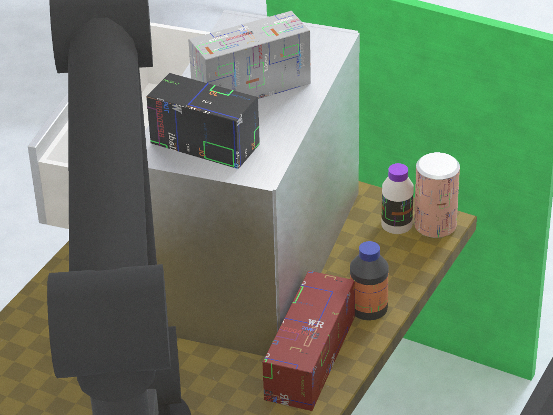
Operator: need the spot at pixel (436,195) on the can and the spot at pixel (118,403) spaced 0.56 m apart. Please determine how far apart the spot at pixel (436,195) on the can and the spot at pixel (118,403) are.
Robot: I'd say 0.99 m.
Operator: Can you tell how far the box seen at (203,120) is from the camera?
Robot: I'd estimate 2.19 m.
